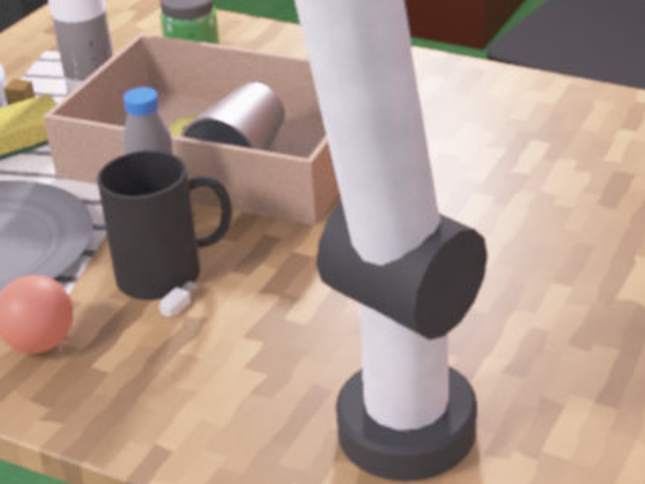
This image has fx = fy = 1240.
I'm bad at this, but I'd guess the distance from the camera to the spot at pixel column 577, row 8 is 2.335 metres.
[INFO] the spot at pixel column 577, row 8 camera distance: 2.655 metres
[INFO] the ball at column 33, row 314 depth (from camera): 1.073 metres
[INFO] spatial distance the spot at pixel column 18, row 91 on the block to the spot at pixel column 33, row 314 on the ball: 0.466 metres
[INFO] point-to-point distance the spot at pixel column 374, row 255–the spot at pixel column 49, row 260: 0.454 metres
